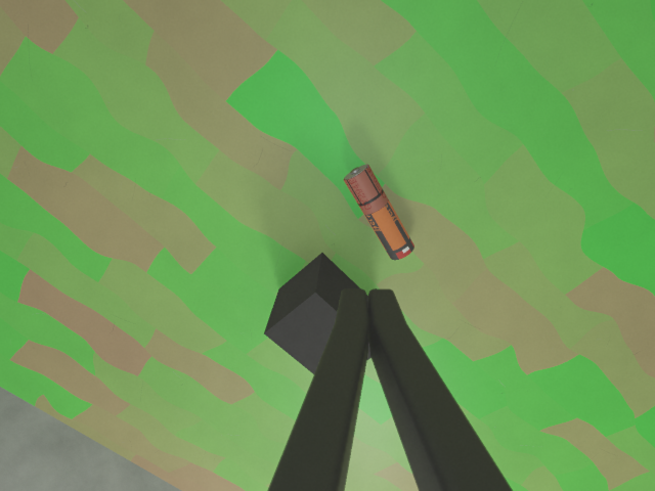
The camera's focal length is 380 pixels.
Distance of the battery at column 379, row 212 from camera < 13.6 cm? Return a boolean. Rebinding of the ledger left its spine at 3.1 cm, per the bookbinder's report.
false
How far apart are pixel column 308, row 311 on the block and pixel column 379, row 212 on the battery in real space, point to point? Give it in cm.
roughly 5.9 cm
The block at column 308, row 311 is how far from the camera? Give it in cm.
roughly 17.9 cm
